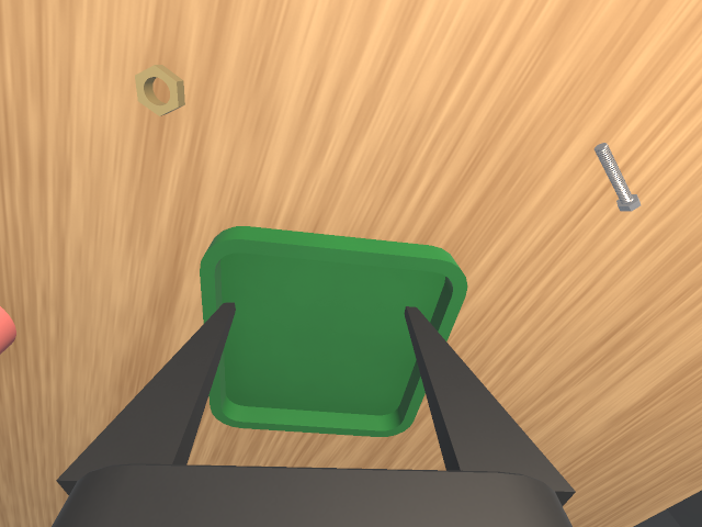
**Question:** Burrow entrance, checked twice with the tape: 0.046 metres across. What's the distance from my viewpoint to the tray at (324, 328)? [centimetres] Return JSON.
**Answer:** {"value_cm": 20.5}

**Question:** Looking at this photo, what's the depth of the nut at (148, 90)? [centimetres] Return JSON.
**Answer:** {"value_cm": 13.1}

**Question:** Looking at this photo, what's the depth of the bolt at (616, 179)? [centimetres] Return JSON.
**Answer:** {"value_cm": 16.9}

